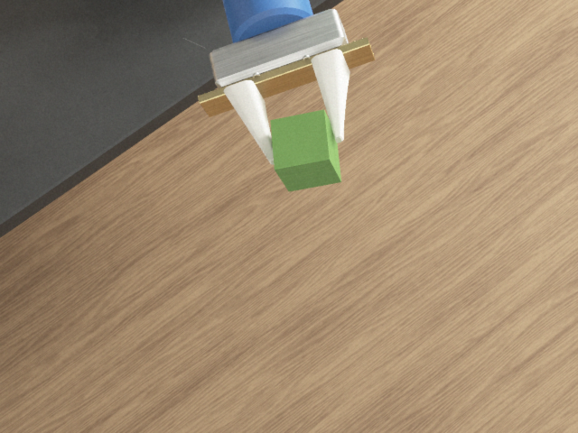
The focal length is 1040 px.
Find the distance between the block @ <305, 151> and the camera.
It's about 626mm away.

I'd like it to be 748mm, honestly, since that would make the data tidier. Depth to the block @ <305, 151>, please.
626mm, roughly.

